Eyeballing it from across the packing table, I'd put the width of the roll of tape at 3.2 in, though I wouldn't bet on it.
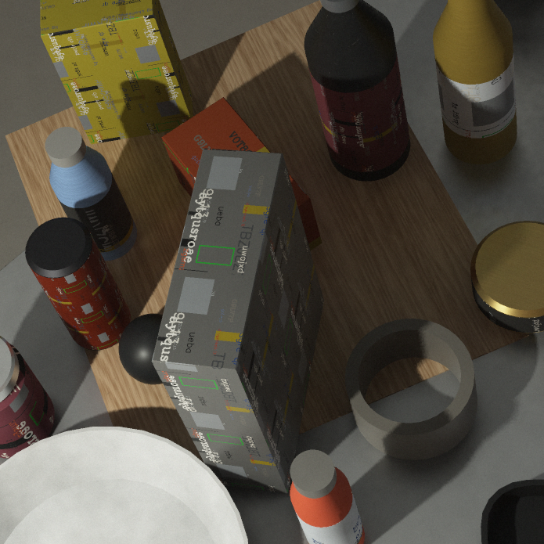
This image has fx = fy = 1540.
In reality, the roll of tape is 3.7 in wide.
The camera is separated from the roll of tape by 46.9 in.
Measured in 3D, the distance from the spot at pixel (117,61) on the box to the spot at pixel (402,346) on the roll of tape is 13.1 in.
